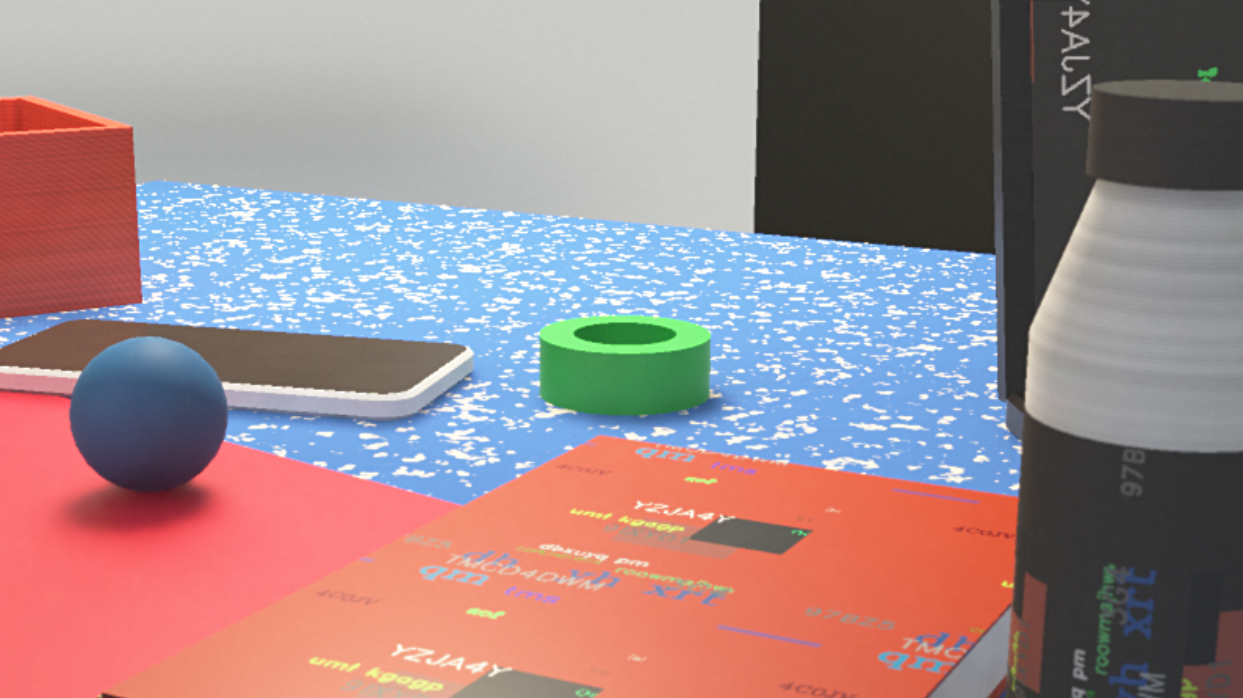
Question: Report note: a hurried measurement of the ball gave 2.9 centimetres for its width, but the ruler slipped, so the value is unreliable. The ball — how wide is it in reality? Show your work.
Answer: Depth ≈ 49.7 cm
Edge pixels: (79, 448), (218, 379)
Apparent span = sqrt((218 - 79)^2 + (448 - 379)^2) = 155 px
Focal length ≈ 1980 px
True span = depth * apparent span / focal length = 49.7 * 155 / 1980 = 3.9 cm
